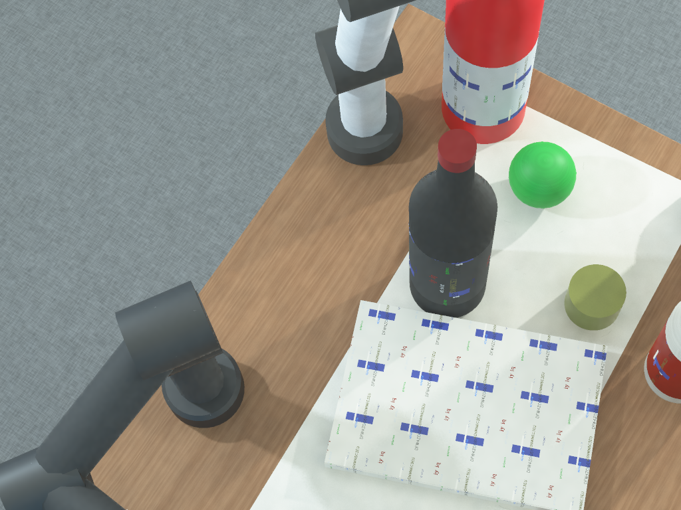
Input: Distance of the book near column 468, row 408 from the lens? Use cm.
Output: 118.7 centimeters.
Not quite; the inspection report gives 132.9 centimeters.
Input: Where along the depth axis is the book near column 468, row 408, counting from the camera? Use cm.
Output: 132.9 centimeters.
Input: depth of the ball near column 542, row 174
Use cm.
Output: 136.7 centimeters.
